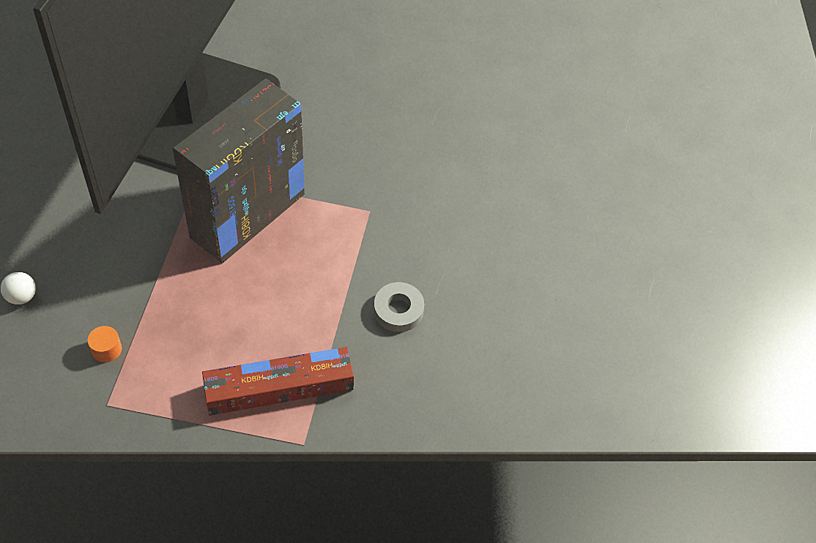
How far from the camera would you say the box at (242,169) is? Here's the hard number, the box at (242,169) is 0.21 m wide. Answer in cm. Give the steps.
True size ≈ 21.0 cm (given)
Endpoints: (185, 215), (301, 118)
Apparent size = √((301 − 185)² + (215 − 118)²) = 151 px
Focal length ≈ 1130 px
Depth = focal length × true size ÷ apparent size = 1130 × 21.0 ÷ 151 = 157.2 cm
